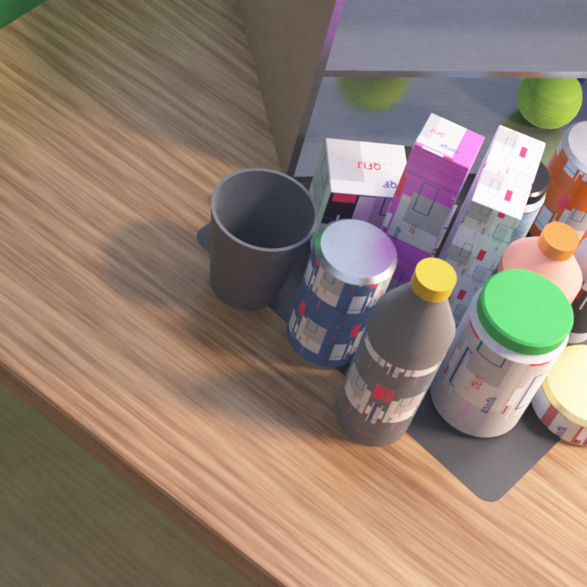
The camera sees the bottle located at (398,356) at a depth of 36.3 inches.
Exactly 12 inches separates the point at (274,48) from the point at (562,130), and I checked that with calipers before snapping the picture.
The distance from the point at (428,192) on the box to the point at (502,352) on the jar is 5.2 inches.
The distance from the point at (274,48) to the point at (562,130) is 12 inches.
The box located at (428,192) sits 37.6 inches from the camera.
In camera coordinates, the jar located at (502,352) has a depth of 36.6 inches.
